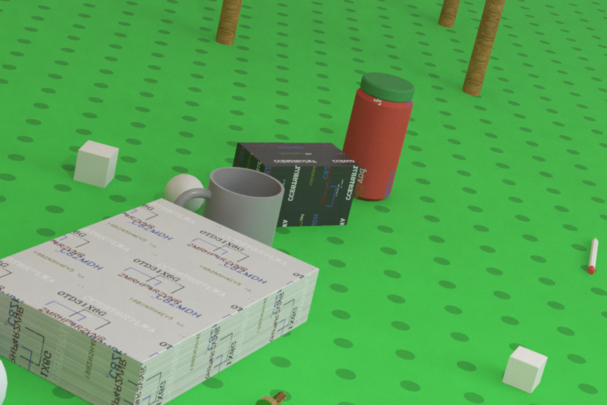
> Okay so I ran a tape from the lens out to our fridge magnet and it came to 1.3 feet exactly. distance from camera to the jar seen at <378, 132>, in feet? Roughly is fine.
Roughly 6 feet from the viewpoint.
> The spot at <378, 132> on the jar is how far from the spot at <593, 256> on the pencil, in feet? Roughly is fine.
About 1 foot, straight-line.
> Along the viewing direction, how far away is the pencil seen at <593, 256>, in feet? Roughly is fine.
It's 6 feet away.
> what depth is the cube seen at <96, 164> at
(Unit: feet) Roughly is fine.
5 feet, roughly.
